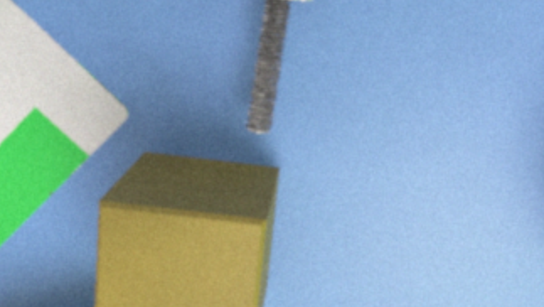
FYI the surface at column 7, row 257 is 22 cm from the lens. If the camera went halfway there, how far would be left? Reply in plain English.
Going by the figure you gave, it's 11 cm.
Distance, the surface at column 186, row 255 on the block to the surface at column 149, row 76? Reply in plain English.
It comes to 6 cm.
